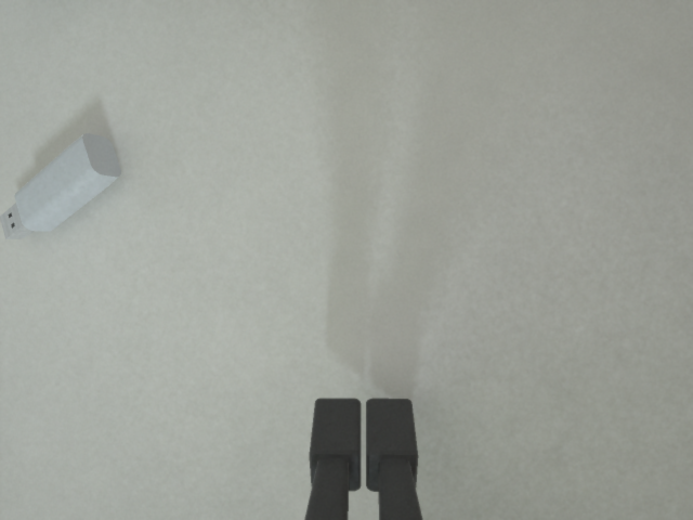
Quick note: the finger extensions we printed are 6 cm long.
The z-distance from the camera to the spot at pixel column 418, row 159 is 11.2 cm.
